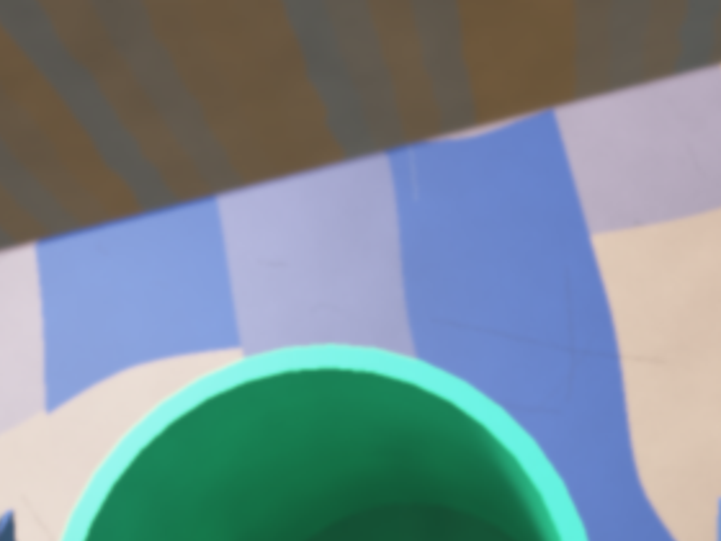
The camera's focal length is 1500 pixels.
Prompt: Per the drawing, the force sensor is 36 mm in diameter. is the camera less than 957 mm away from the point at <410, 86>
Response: yes

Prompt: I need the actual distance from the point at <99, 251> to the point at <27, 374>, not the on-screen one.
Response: about 31 mm

